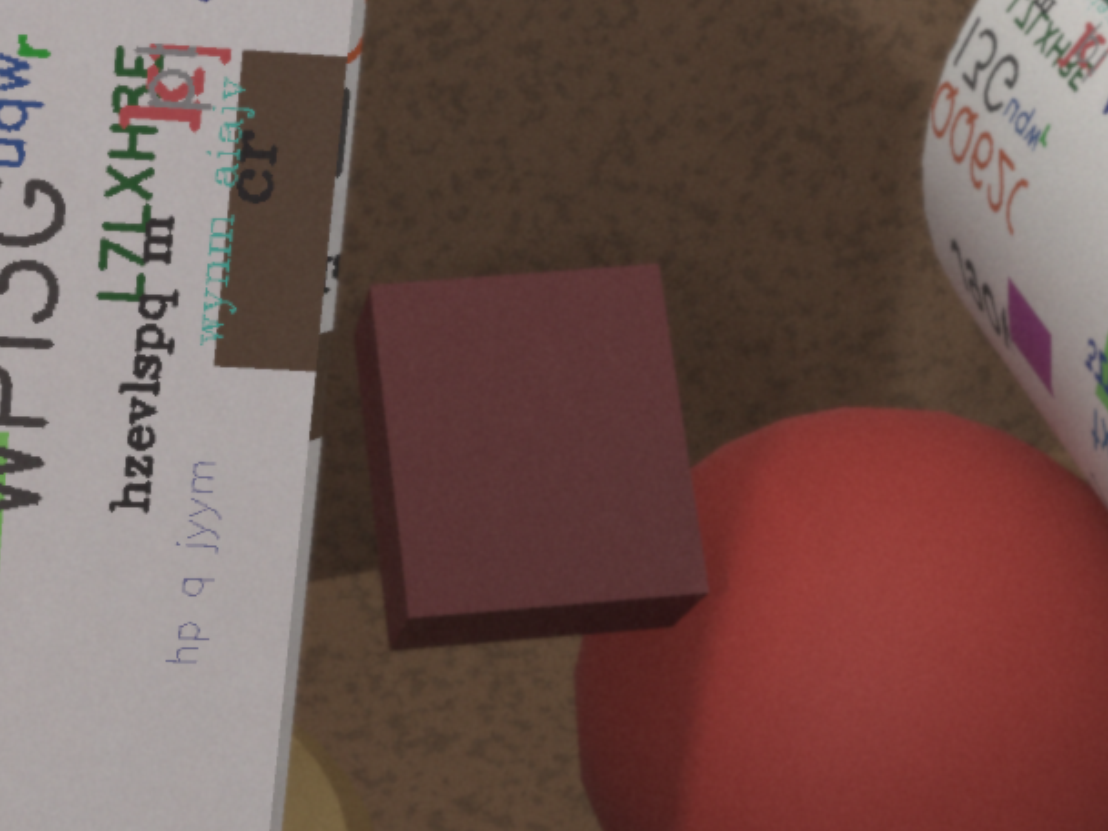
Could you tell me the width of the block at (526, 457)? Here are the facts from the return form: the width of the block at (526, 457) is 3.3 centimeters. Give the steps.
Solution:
Actual size: about 3.3 cm (your figure)
So the width is 3.3 cm.
